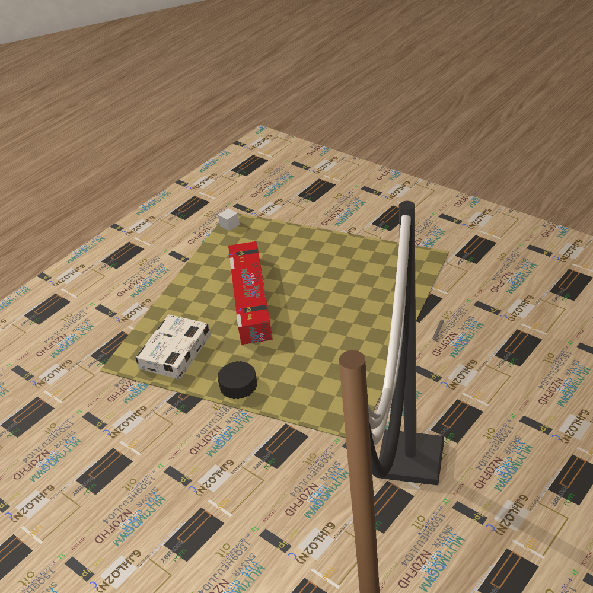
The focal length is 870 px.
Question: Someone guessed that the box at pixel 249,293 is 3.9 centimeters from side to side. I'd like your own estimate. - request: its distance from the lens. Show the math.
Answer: True span ≈ 4.5 cm
Opposite edges: (234, 295), (264, 290)
Span in pixels = √((264 − 234)² + (295 − 290)²) = 30 px
Depth = focal length × true span / span in pixels = 870 × 4.5 / 30 = 130.5 cm
